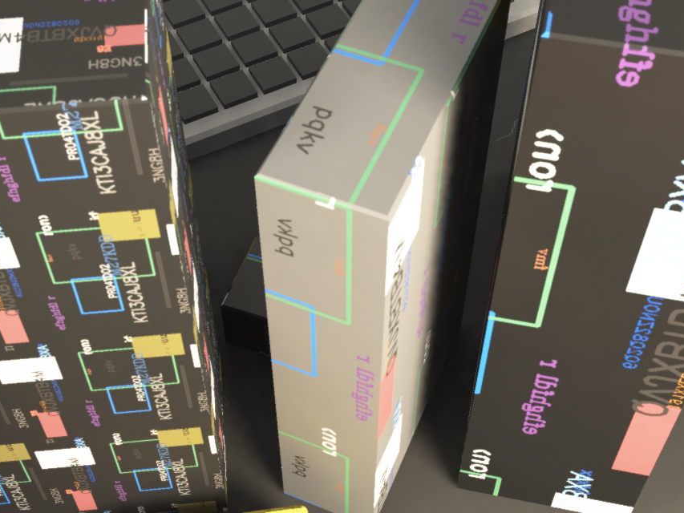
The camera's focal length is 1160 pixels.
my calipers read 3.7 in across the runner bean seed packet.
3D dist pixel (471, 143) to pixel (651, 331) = 2.9 in
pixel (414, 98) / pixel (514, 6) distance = 10.9 in
